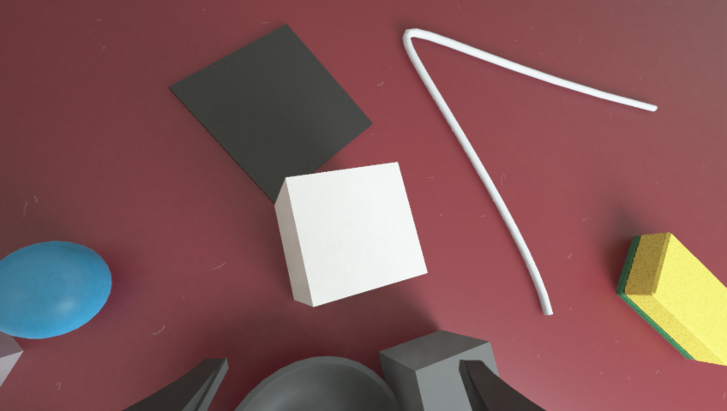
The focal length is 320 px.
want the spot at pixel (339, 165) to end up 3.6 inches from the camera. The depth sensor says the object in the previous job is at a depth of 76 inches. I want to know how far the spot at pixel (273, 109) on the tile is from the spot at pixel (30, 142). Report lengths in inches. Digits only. 4.8
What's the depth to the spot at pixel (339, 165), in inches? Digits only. 8.5
